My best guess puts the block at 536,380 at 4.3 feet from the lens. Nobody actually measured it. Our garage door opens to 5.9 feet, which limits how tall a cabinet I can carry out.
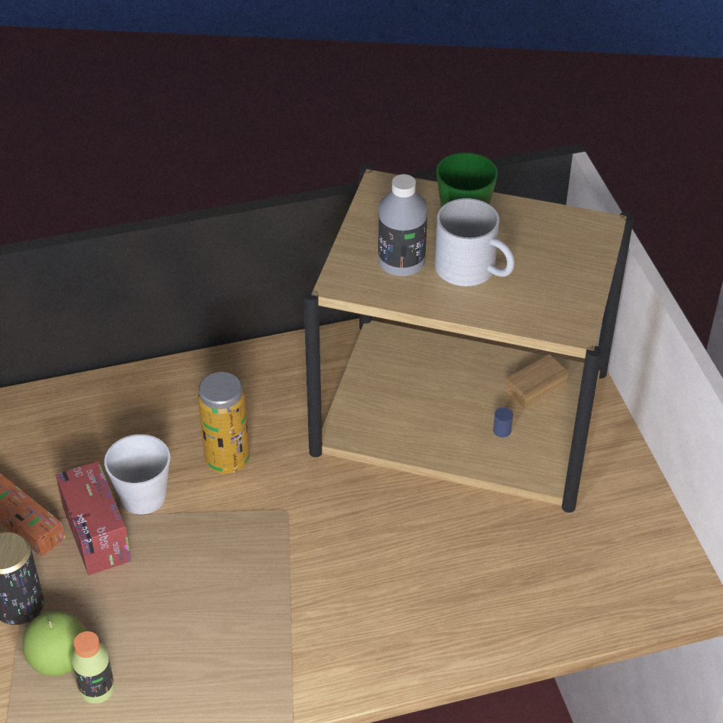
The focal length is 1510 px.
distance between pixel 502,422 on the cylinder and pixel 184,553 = 1.6 feet
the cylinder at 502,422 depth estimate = 7.1 feet
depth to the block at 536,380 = 7.3 feet
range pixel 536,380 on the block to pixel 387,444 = 0.8 feet
